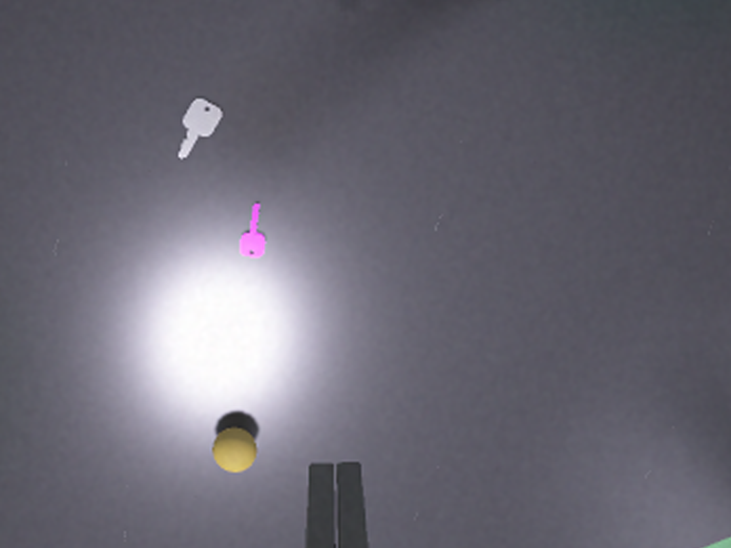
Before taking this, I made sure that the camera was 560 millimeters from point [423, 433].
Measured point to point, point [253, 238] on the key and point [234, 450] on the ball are 199 millimeters apart.
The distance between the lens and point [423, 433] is 560 millimeters.
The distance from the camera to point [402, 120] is 458 millimeters.
